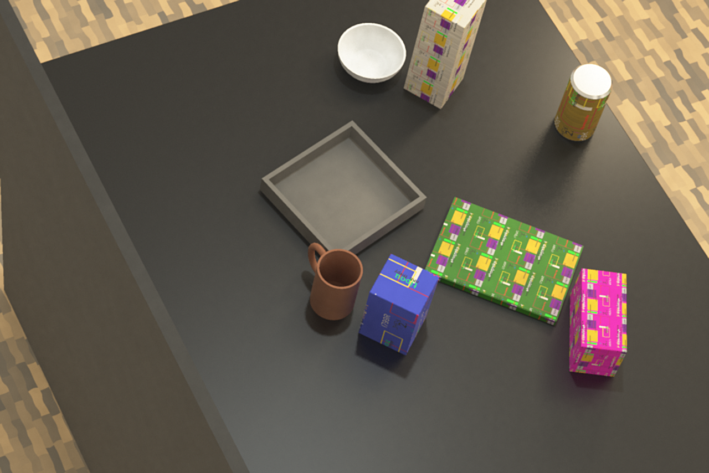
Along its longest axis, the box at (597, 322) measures 15cm.
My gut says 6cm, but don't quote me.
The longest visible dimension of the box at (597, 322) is 15cm.
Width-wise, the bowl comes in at 11cm.
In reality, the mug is 7cm wide.
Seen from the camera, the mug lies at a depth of 295cm.
